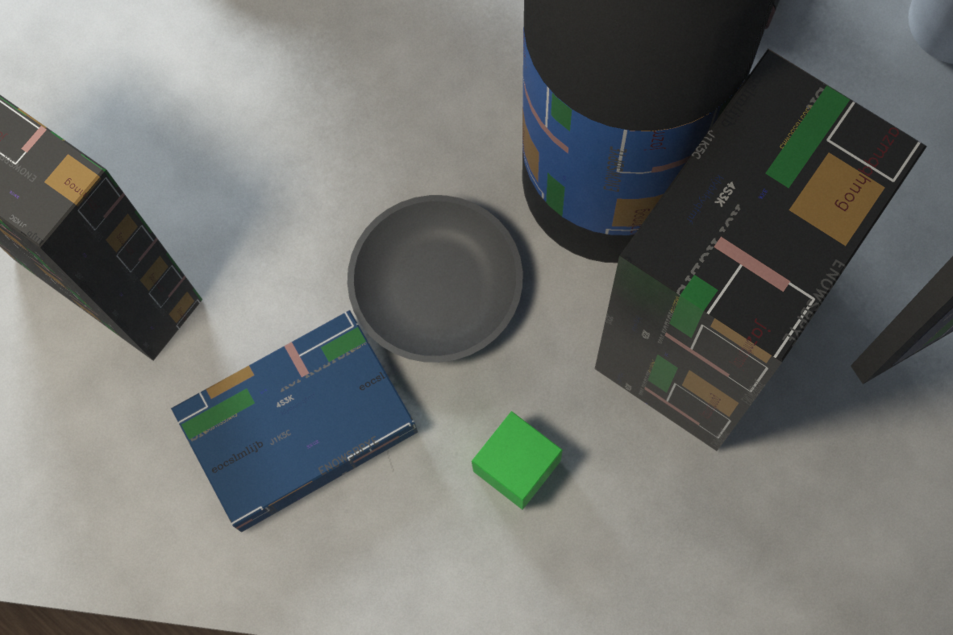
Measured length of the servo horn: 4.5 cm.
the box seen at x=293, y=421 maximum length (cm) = 8.9
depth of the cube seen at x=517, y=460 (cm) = 61.6
